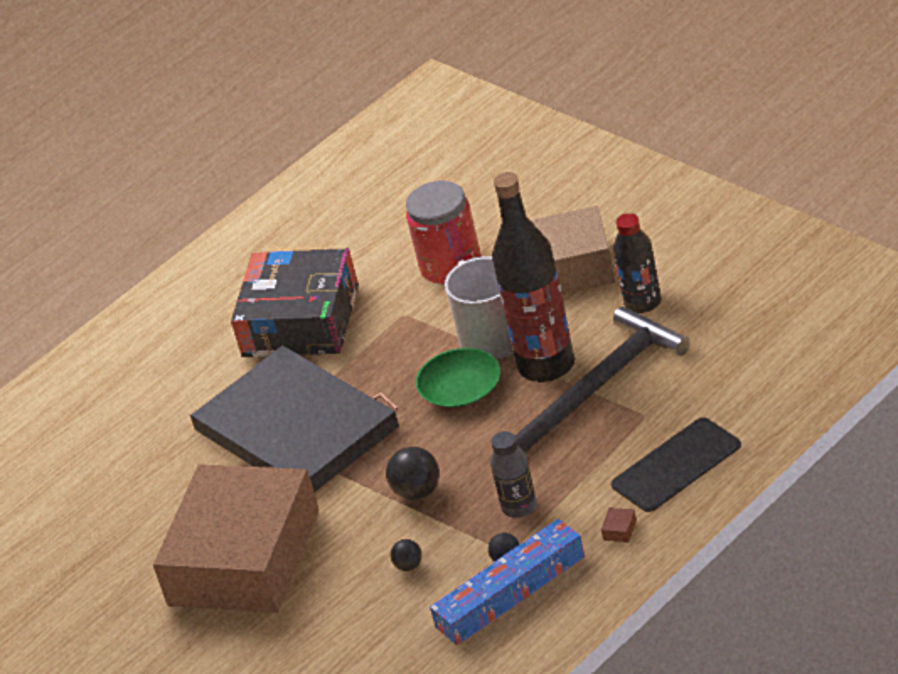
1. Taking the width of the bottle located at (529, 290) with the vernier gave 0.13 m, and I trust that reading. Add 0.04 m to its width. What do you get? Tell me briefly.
That comes to 0.17 m.
